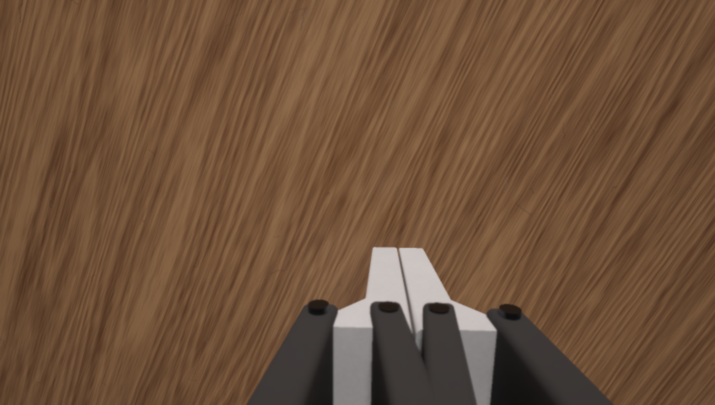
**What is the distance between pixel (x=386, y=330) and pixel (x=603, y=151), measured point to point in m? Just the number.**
0.132

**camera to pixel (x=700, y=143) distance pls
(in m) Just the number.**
0.16

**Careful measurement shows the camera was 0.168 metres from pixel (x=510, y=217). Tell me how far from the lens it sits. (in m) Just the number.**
0.168

